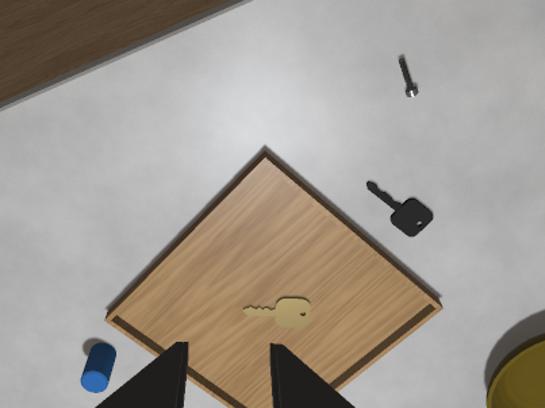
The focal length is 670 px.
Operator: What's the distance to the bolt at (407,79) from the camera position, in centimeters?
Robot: around 41.8 centimeters
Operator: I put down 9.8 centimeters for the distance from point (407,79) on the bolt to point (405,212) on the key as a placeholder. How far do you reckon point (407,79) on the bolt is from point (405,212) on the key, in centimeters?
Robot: around 9.4 centimeters
